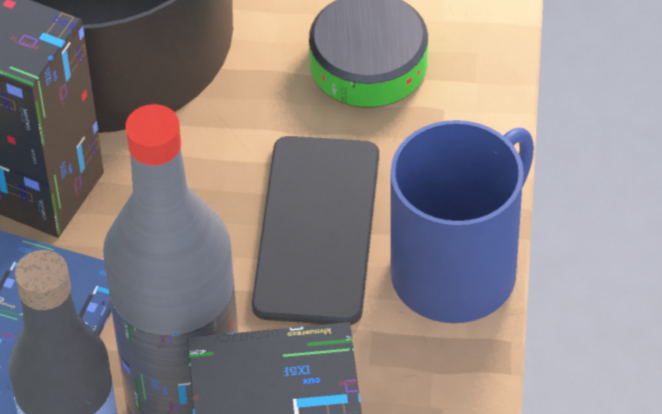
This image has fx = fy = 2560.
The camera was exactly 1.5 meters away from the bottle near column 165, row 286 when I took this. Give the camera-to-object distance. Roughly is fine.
1.5 meters

